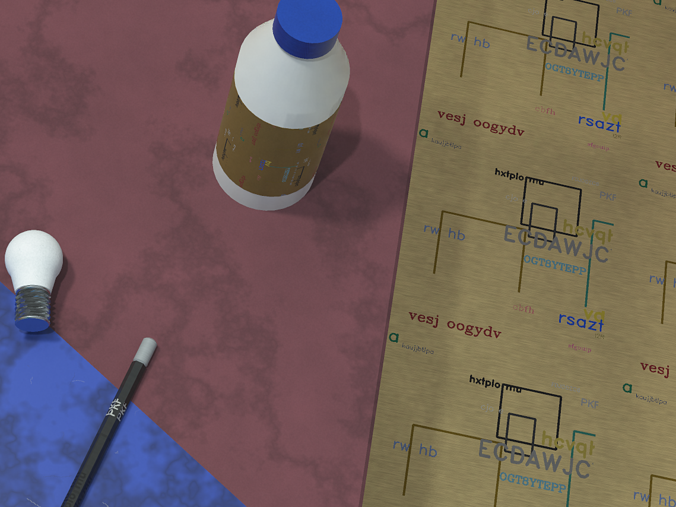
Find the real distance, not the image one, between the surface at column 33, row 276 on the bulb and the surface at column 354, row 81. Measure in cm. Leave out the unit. 21.5
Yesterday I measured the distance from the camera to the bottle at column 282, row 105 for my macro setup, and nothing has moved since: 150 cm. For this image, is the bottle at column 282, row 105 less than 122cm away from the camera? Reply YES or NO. NO
